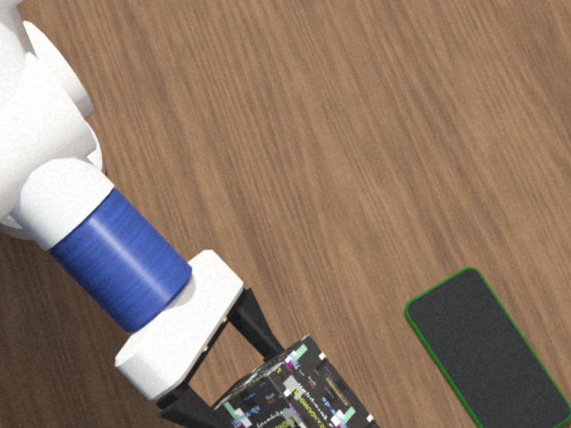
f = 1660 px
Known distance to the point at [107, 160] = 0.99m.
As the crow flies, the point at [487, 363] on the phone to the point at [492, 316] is 0.03m.
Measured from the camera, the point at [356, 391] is 0.95m away.
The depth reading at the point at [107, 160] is 0.99m.
